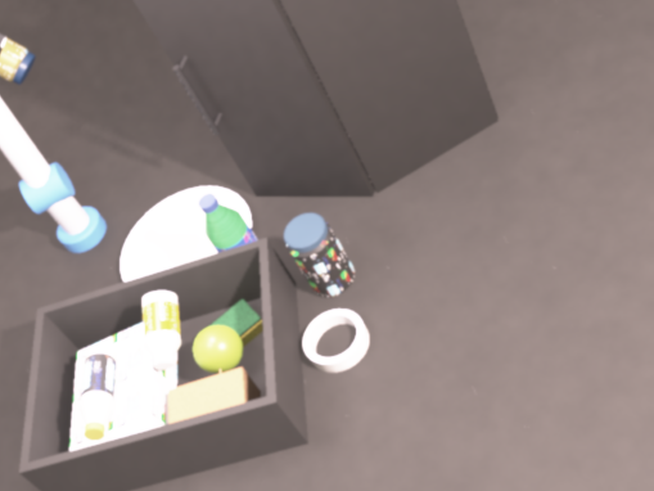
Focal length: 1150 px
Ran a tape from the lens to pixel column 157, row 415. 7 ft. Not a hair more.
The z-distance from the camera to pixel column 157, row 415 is 7 ft.
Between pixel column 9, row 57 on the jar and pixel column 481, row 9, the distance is 3.6 ft.
